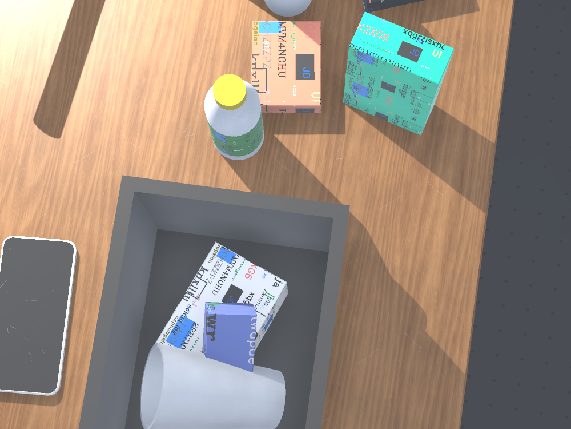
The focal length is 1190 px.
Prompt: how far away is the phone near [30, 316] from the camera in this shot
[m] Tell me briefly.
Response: The depth of the phone near [30, 316] is 1.179 metres.

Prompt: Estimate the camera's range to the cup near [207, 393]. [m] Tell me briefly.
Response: Relative to the camera, the cup near [207, 393] sits at a depth of 1.019 metres.

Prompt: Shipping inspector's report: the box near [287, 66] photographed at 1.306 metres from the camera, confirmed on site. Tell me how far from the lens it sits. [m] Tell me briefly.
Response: The distance between the lens and the box near [287, 66] is 1.306 metres.

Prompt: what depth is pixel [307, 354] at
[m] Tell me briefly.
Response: The range from the camera to pixel [307, 354] is 1.265 metres.

